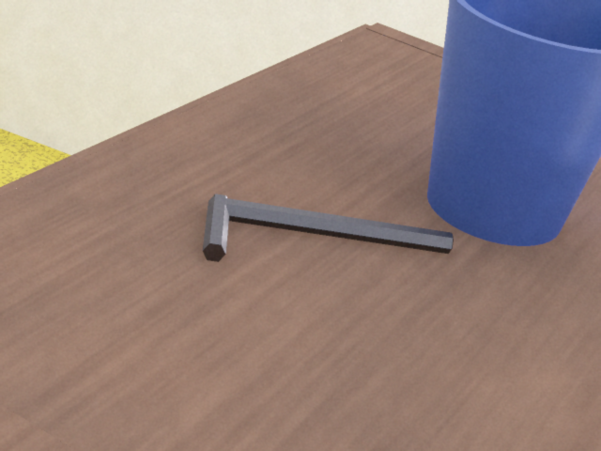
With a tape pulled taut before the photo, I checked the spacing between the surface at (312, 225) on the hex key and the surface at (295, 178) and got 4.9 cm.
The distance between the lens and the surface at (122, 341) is 37.7 cm.
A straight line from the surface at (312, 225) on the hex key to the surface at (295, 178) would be 4.9 cm long.
